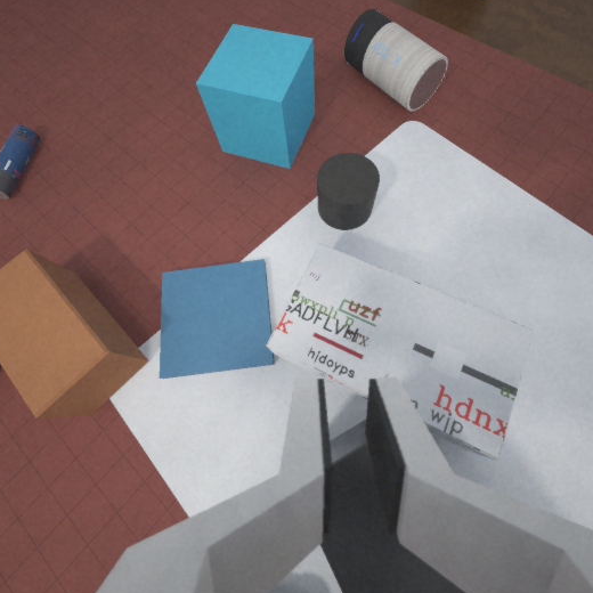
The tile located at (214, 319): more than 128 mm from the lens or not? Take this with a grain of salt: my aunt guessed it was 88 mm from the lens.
Yes.
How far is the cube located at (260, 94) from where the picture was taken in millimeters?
Depth: 161 mm.
